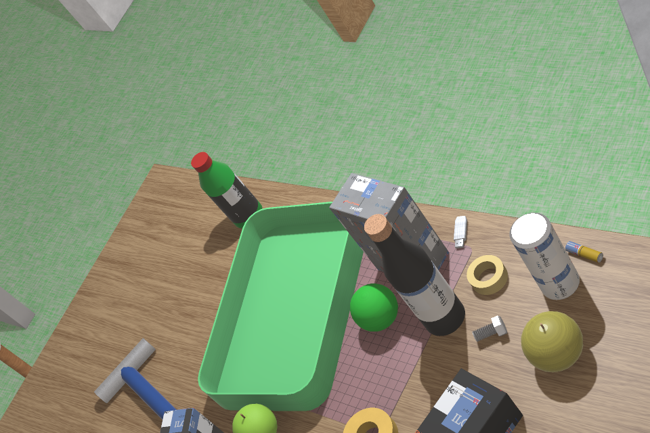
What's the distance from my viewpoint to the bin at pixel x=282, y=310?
1.66 m
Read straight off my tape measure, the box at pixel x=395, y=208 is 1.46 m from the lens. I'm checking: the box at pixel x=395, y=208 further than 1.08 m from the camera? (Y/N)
Y
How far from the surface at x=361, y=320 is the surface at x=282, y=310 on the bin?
0.18 m
